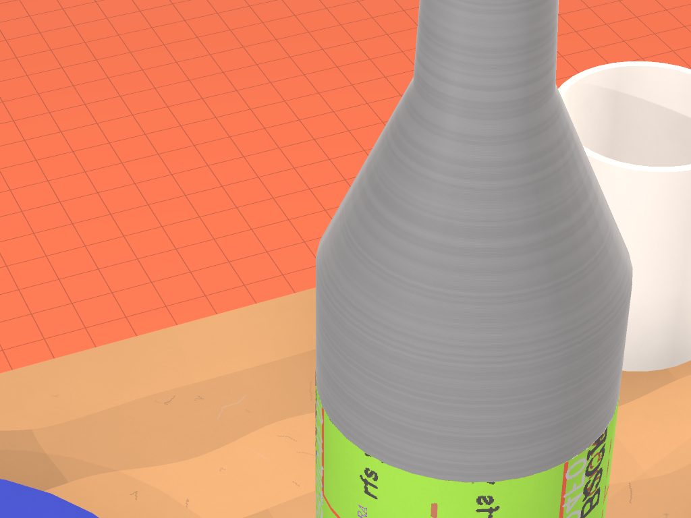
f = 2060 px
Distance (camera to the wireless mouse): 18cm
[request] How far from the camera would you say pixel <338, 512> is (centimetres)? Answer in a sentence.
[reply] The z-distance from the camera to pixel <338, 512> is 51.8 centimeters.
